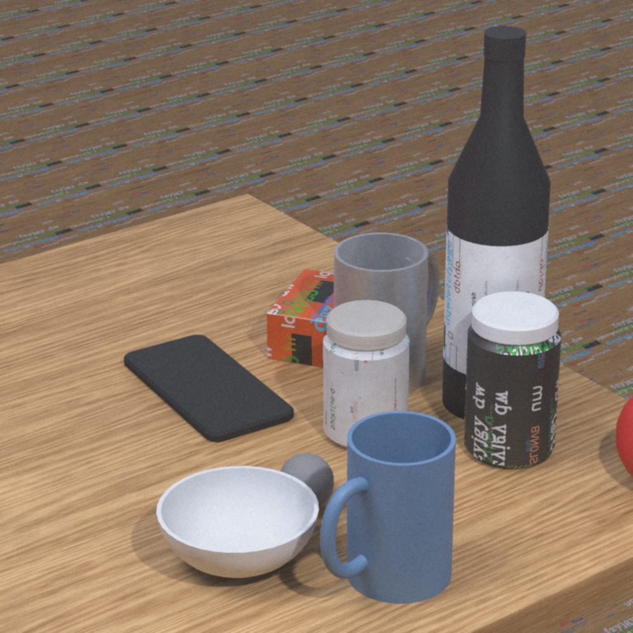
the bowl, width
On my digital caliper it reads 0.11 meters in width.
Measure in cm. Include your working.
Physical size = 11.0 cm (from the question)
There's nothing to calculate: the width is 11.0 cm.
